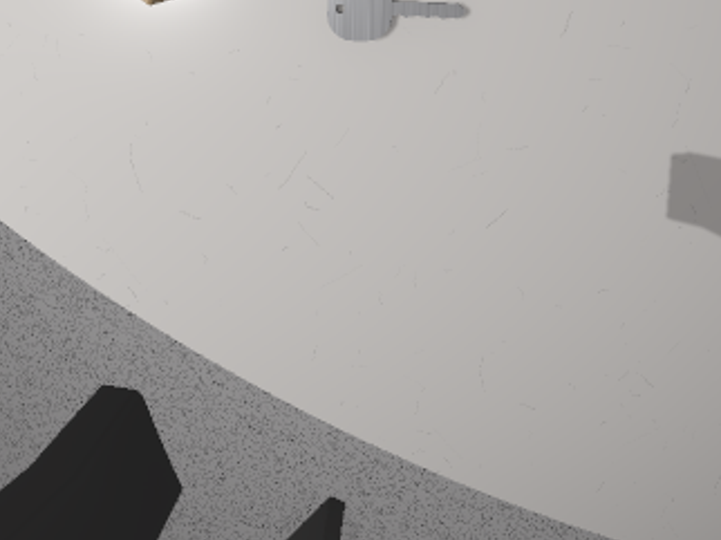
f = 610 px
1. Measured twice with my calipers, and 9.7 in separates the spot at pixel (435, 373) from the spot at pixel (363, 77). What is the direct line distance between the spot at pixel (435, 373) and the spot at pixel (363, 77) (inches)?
9.7 in
